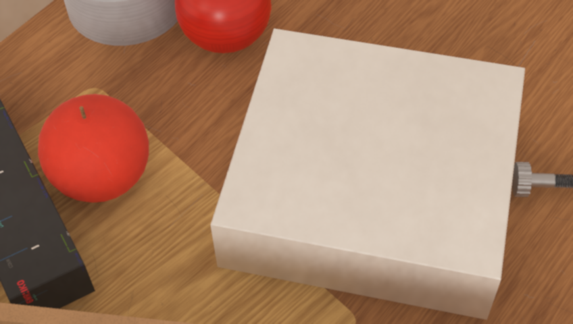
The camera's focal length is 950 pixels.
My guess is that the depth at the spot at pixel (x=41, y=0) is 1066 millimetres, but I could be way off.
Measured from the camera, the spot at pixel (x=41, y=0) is 1153 millimetres away.
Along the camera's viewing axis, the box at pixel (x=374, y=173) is 603 millimetres out.
